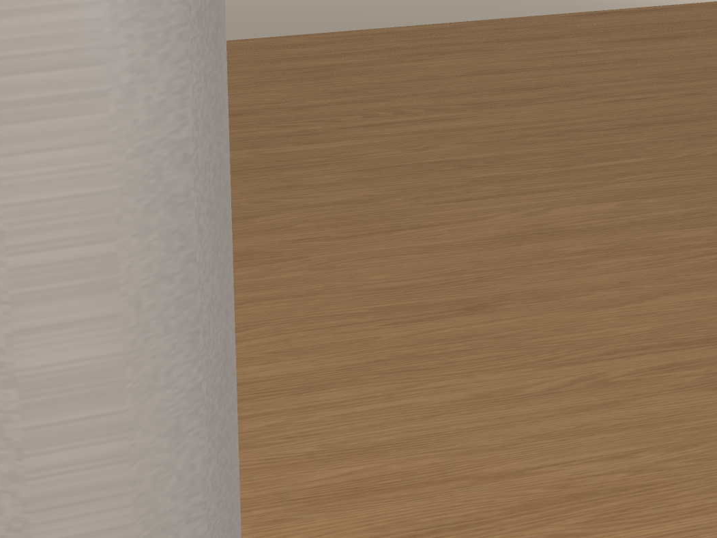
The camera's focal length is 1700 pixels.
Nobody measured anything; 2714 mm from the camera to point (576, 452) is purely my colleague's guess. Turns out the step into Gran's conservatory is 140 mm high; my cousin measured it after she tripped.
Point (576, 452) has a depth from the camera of 2662 mm.
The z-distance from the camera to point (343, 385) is 2872 mm.
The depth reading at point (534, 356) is 2991 mm.
